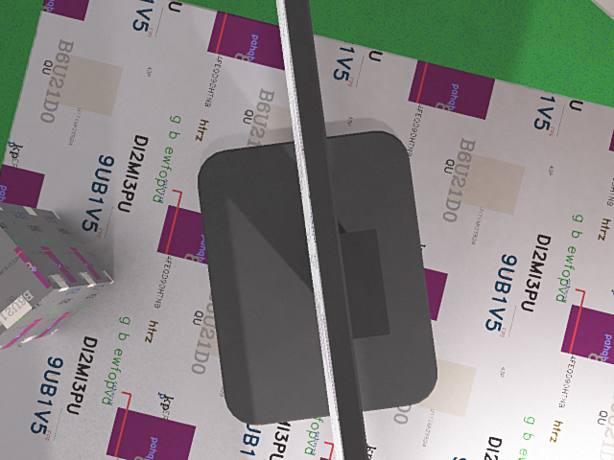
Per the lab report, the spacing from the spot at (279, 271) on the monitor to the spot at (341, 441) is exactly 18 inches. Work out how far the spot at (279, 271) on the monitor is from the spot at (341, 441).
18 inches
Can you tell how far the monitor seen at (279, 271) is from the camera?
31.2 inches.
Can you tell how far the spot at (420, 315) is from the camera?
31.2 inches.
